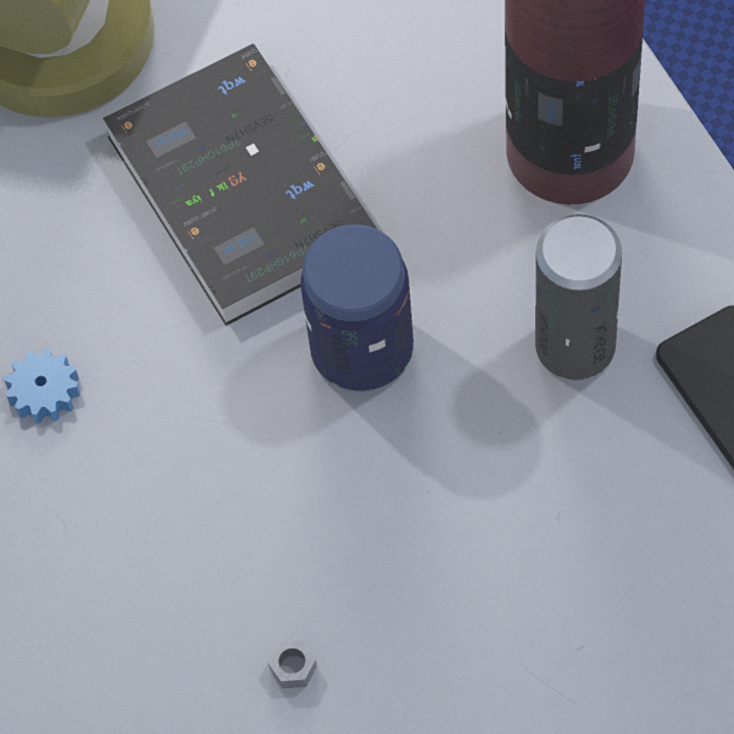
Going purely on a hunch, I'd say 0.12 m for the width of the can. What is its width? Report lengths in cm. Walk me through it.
Distance ≈ 173.5 cm
Edge pixels: (536, 295), (618, 298)
Size in the image = √((618 - 536)² + (298 - 295)²) = 82 px
Focal length ≈ 2780 px
True size = distance · size in the image / focal length = 173.5 · 82 / 2780 = 5.1 cm
